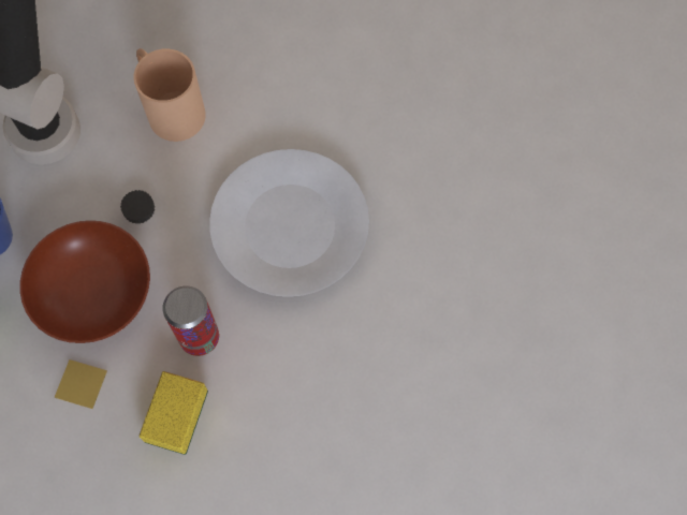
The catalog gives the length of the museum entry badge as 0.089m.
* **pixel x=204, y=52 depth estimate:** 1.466m
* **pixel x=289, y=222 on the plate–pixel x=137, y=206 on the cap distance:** 0.205m
